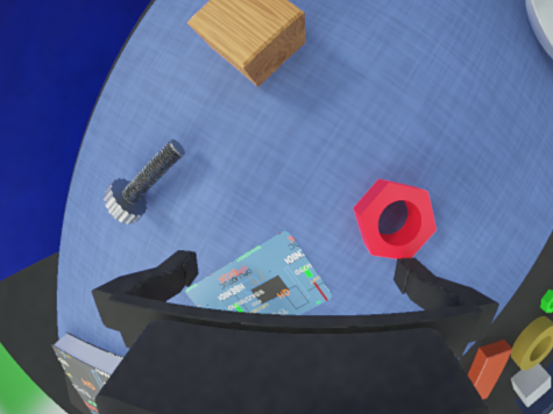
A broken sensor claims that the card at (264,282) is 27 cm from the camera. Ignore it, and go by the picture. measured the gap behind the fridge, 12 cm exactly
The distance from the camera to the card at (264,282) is 15.7 cm.
